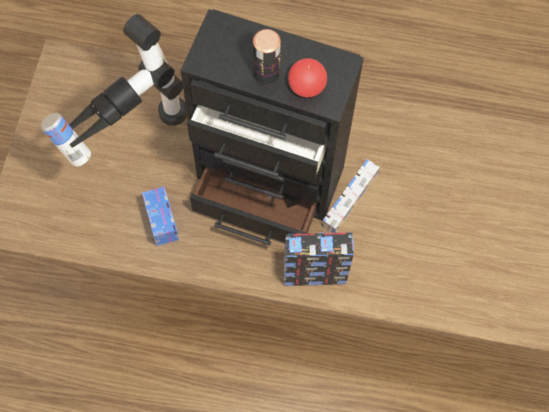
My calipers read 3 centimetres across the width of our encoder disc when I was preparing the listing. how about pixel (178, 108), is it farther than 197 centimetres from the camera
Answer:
Yes
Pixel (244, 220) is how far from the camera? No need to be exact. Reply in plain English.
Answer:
Approximately 235 centimetres.
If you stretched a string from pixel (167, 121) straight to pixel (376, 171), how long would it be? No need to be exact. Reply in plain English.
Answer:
About 56 centimetres.
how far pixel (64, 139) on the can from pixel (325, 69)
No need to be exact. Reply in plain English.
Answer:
About 62 centimetres, straight-line.
